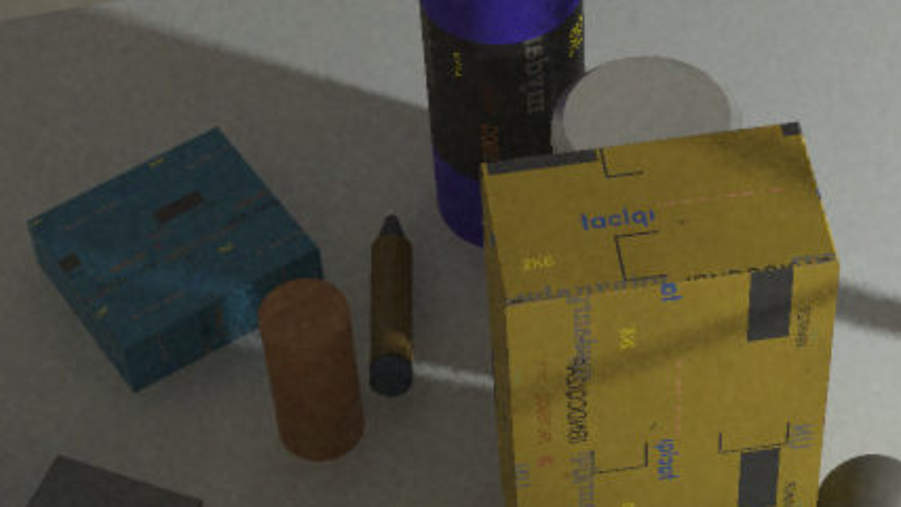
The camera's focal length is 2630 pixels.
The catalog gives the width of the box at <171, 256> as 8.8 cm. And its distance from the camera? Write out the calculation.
Physical size = 8.8 cm (from the question)
Edges: (73, 311), (279, 202)
Size in the image = √((279 − 73)² + (311 − 202)²) = 233 px
Distance = focal length × physical size ÷ size in the image = 2630 × 8.8 ÷ 233 = 99.3 cm
